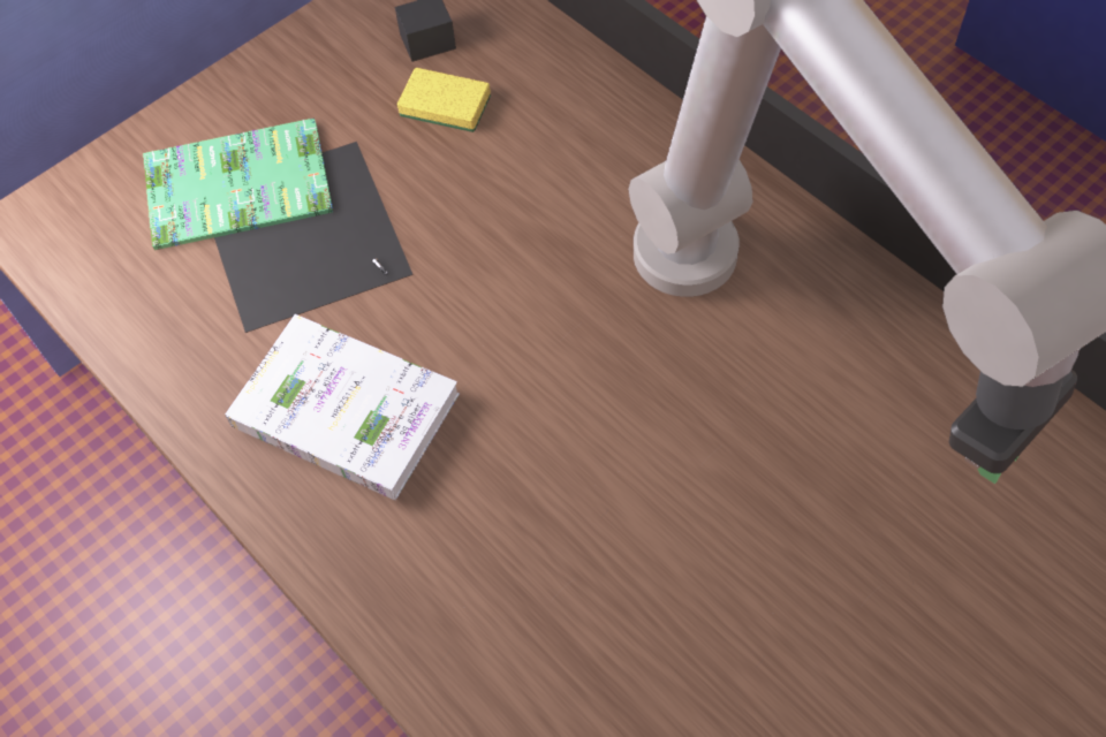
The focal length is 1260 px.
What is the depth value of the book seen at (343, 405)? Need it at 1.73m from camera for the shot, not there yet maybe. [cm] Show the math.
Real span ≈ 16.7 cm
Edge pixels: (315, 463), (368, 345)
Span in the image = √((368 − 315)² + (463 − 345)²) = 129 px
Depth = focal length × real span ÷ span in the image = 1260 × 16.7 ÷ 129 = 163.1 cm
